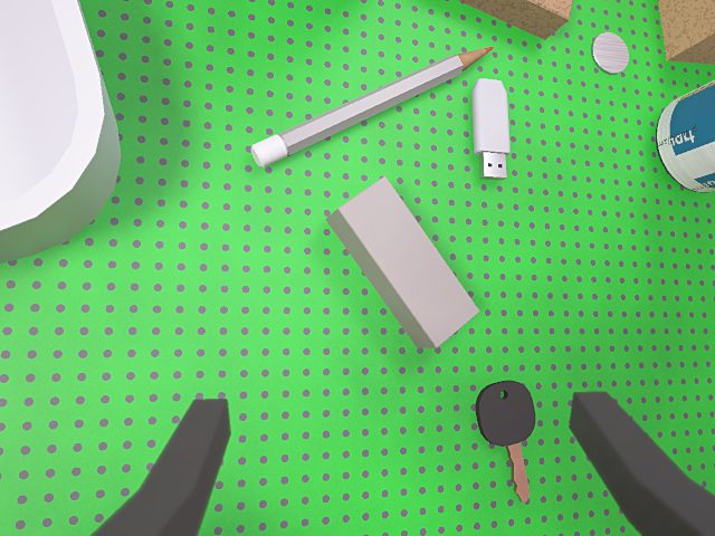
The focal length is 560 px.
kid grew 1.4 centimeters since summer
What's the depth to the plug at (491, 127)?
26.2 centimeters
